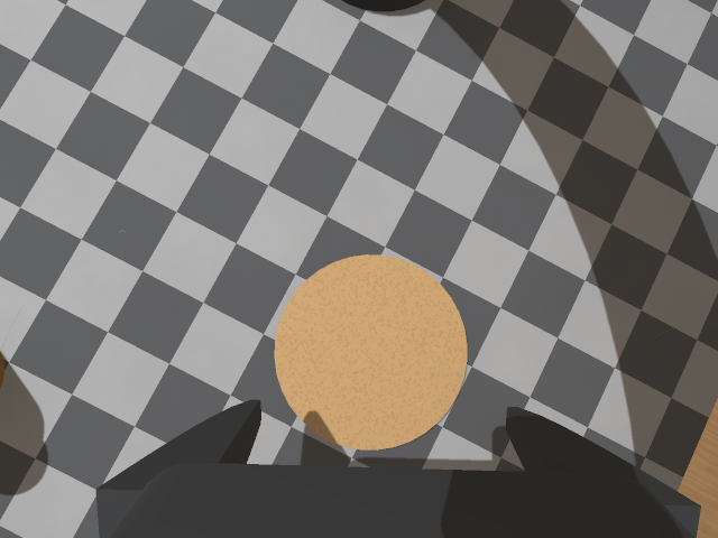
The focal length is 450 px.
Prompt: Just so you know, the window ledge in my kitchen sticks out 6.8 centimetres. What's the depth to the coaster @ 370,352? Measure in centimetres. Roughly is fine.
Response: The coaster @ 370,352 sits about 23 centimetres away.

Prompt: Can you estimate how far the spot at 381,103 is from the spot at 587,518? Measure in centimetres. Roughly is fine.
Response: 21 centimetres

